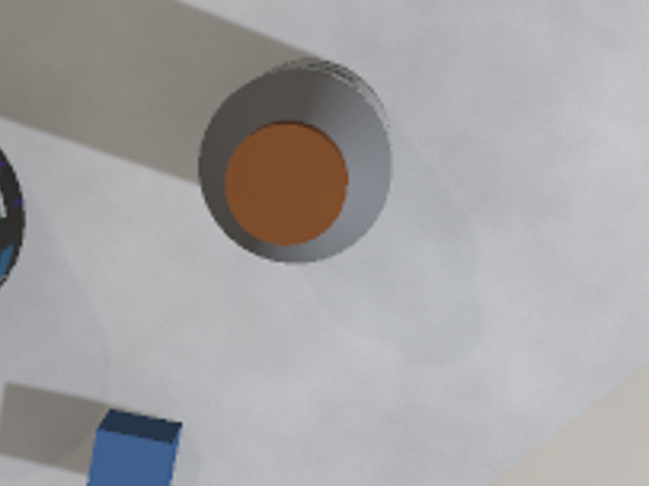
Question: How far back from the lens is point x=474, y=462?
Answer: 20.1 inches

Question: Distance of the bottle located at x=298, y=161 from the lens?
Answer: 14.6 inches

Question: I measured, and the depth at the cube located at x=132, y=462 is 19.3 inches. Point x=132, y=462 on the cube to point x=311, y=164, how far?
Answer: 6.3 inches

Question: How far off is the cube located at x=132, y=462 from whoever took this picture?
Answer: 19.3 inches

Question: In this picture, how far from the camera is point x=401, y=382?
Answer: 20 inches

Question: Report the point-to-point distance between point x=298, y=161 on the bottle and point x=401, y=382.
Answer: 6.2 inches

